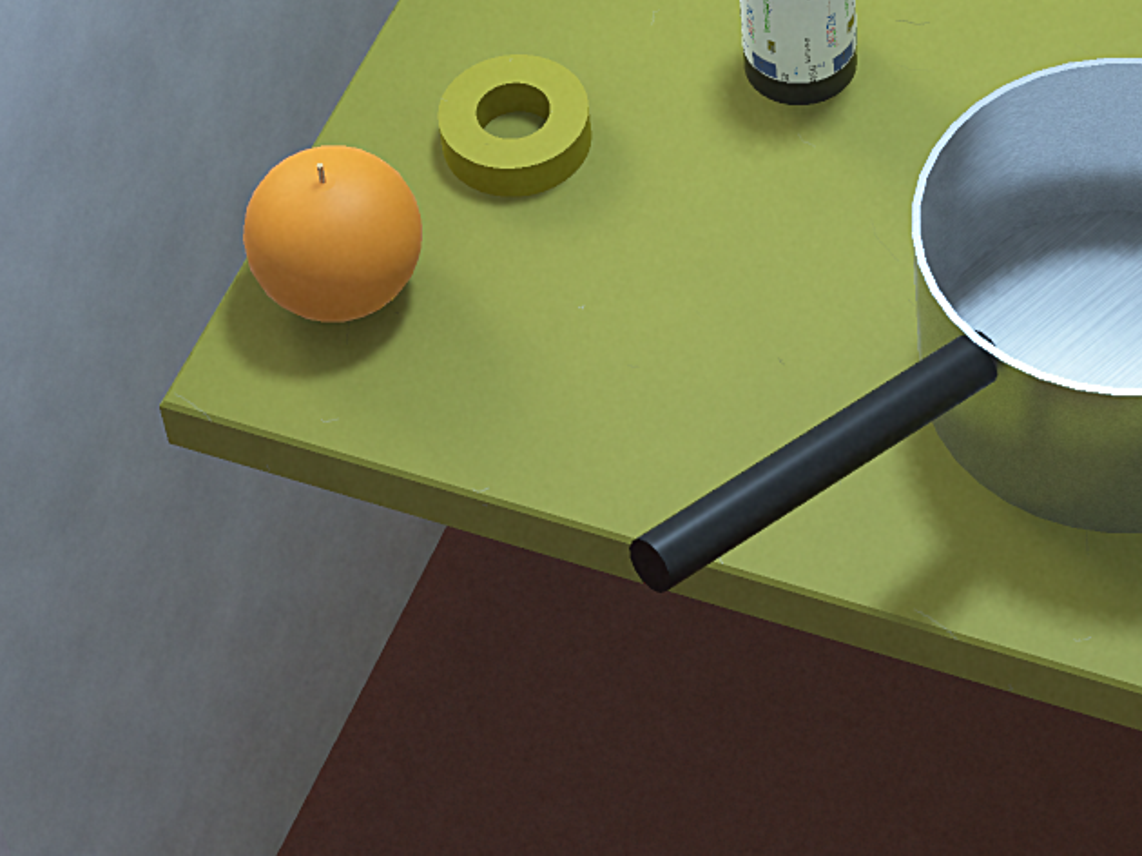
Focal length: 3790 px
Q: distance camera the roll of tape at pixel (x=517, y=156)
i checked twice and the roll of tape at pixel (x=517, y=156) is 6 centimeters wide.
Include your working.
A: Real size: about 6.0 cm, as given
Edge pixels: (440, 136), (587, 115)
Size in pixels = sqrt((587 - 440)^2 + (136 - 115)^2) = 148 px
Depth = focal length * real size / size in pixels = 3790 * 6.0 / 148 = 153.6 cm
